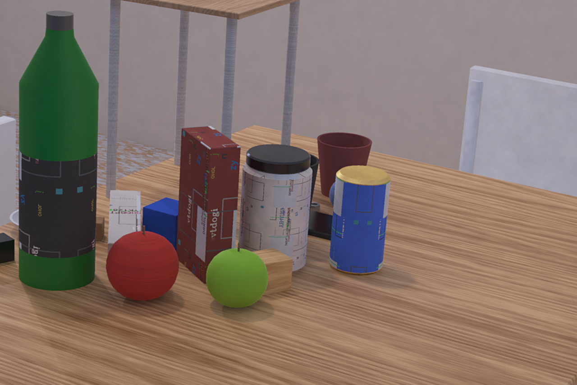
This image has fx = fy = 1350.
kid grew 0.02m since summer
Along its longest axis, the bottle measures 0.32m.
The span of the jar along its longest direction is 0.13m.
